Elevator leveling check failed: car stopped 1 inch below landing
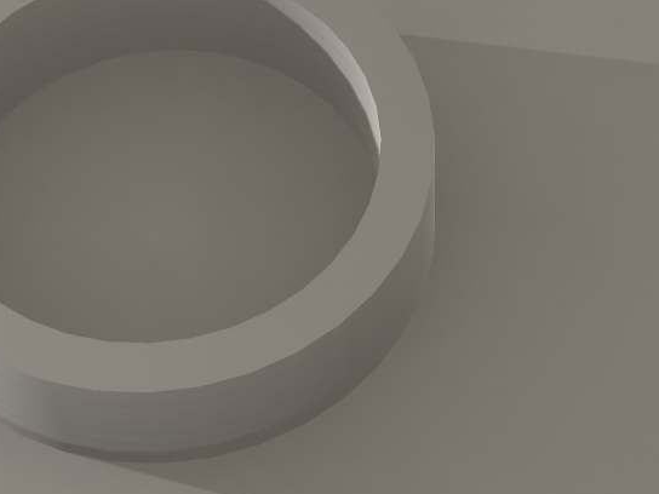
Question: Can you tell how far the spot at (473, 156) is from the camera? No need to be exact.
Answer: 18 inches

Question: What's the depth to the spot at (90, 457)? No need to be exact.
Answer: 17 inches

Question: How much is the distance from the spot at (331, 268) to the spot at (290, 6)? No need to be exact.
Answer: 2 inches

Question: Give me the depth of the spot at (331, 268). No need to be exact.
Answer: 16 inches

